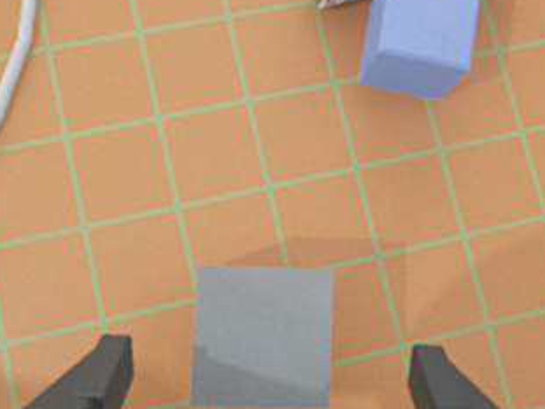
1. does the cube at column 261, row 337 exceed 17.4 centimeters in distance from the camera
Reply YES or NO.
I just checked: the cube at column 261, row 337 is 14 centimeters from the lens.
NO
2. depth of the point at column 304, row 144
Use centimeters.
18.3 centimeters
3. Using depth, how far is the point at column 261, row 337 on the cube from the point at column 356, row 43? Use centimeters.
10.2 centimeters
